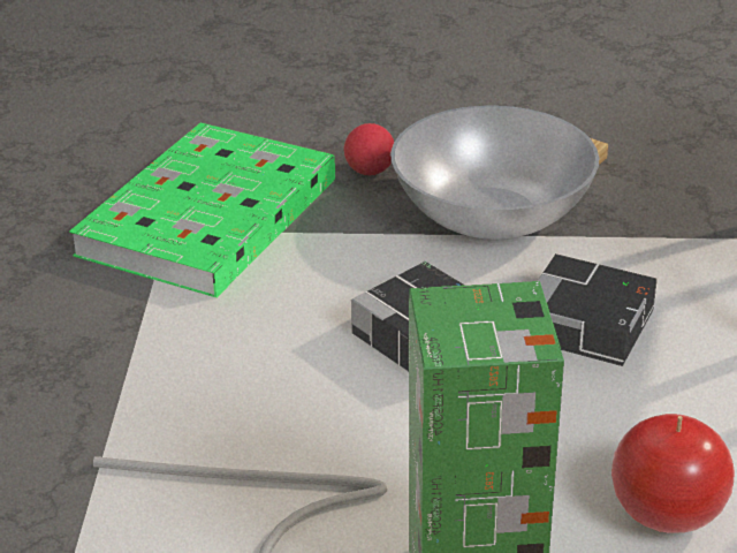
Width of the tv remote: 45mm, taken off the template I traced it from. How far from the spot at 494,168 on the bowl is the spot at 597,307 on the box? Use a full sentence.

From the spot at 597,307 on the box to the spot at 494,168 on the bowl it is 228mm.

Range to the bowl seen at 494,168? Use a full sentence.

The distance between the lens and the bowl seen at 494,168 is 1224mm.

